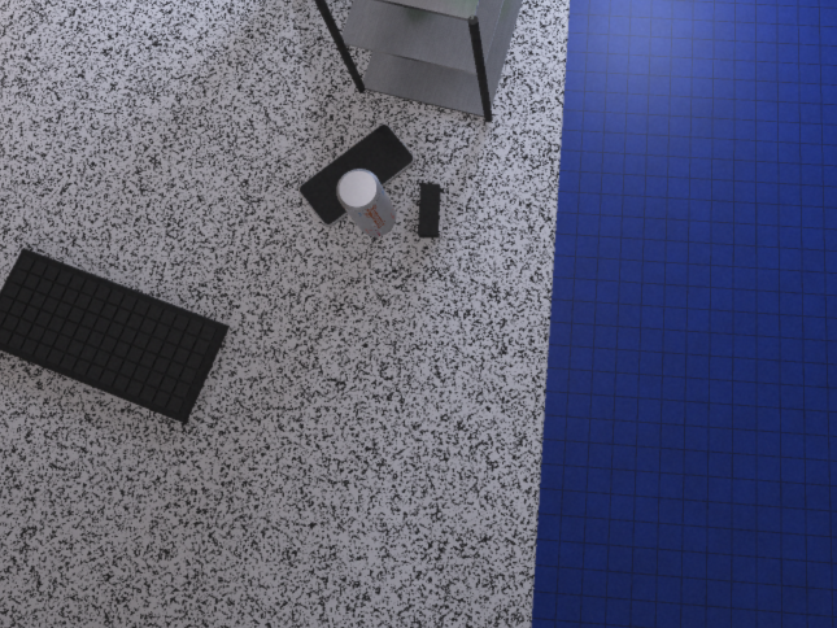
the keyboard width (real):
13 centimetres
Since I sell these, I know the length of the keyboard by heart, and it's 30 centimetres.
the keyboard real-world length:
30 centimetres
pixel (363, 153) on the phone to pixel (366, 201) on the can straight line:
16.6 centimetres
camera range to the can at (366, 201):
112.4 centimetres
